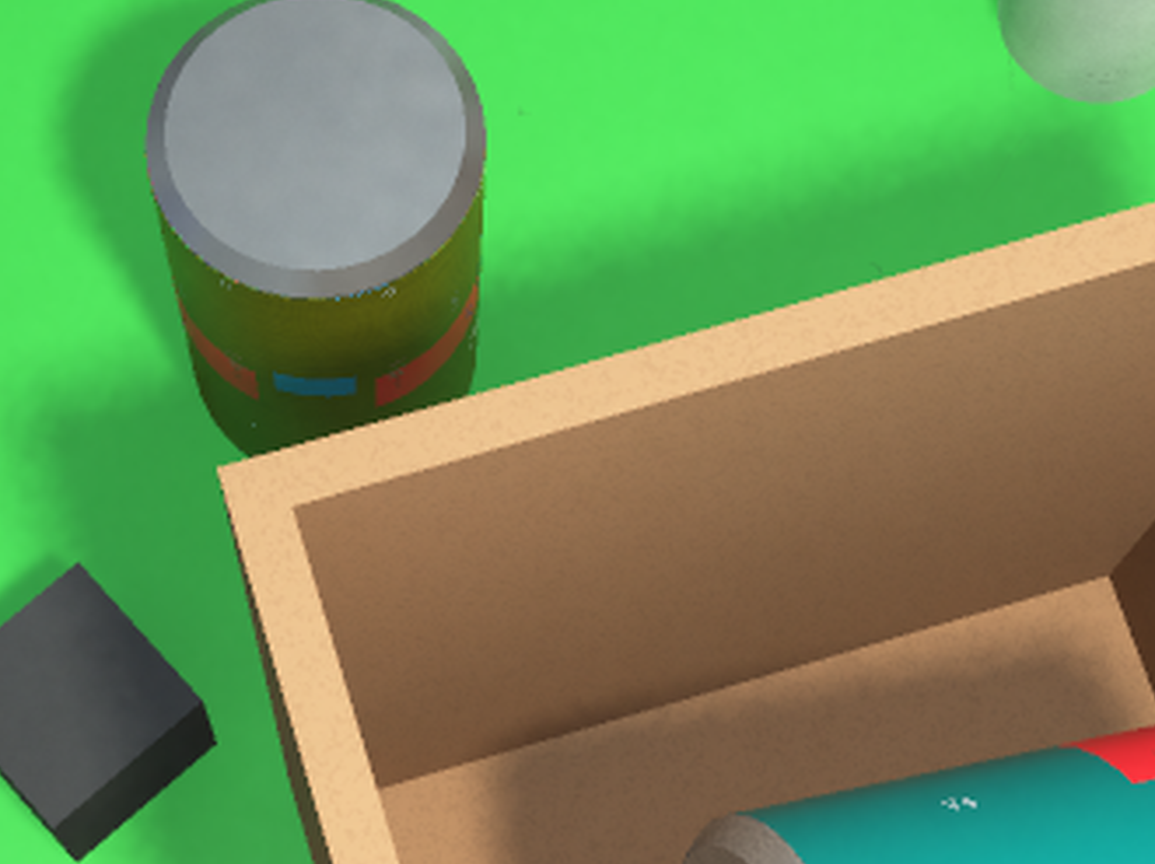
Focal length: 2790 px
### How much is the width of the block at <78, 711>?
Roughly 4.2 cm

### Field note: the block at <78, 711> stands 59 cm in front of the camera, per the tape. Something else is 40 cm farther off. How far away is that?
99 cm

